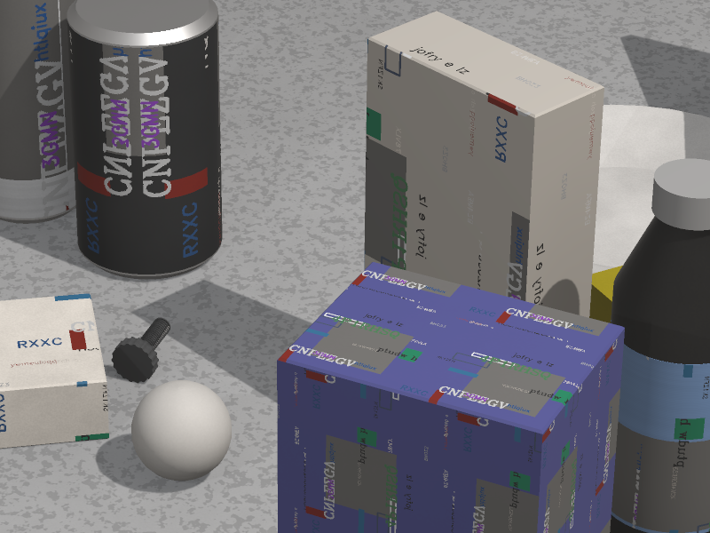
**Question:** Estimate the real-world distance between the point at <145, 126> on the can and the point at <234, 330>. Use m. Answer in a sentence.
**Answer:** Going straight from the point at <145, 126> on the can to the point at <234, 330> covers 0.097 m.

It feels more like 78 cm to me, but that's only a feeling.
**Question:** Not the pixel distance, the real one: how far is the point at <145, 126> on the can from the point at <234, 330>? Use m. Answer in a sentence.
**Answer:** The Euclidean distance from the point at <145, 126> on the can to the point at <234, 330> measures 0.097 m.

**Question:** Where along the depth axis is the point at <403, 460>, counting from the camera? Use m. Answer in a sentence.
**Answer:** The distance from the camera to the point at <403, 460> is 0.811 m.

